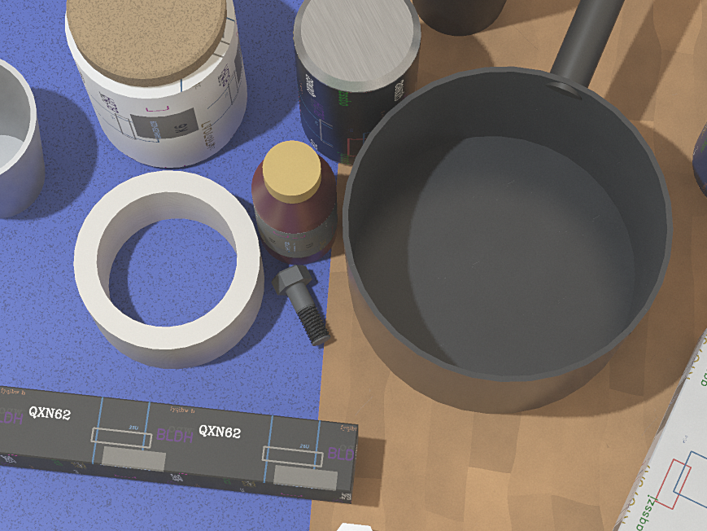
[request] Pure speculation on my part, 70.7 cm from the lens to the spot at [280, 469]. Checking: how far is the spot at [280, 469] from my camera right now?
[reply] ~90.8 cm
